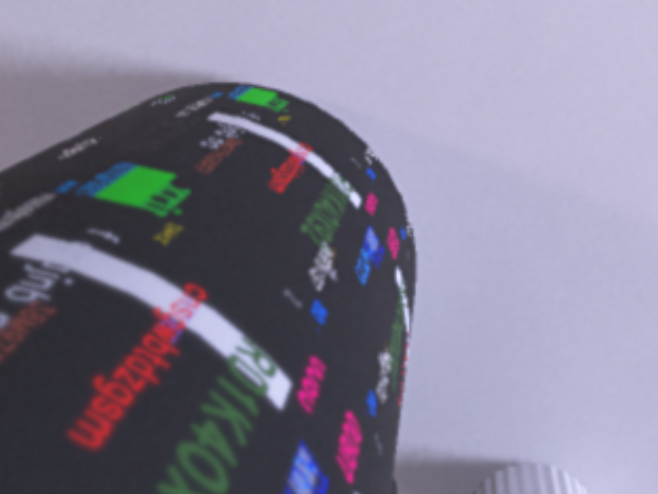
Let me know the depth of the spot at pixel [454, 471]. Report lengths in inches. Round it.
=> 7 inches
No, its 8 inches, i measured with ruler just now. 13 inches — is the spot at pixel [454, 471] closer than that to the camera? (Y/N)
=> Y
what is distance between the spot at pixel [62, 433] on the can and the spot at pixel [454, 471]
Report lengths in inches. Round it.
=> 6 inches
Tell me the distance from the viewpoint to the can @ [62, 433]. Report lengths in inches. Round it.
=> 2 inches
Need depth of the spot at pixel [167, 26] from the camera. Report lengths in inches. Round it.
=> 7 inches
